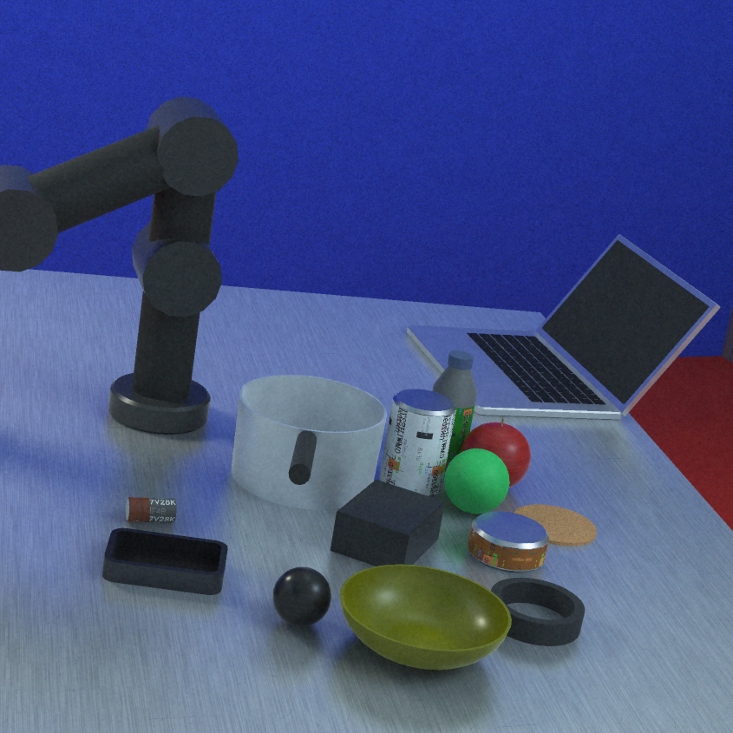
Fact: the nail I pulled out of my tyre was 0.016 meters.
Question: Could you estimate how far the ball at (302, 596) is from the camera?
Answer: 1.55 meters.

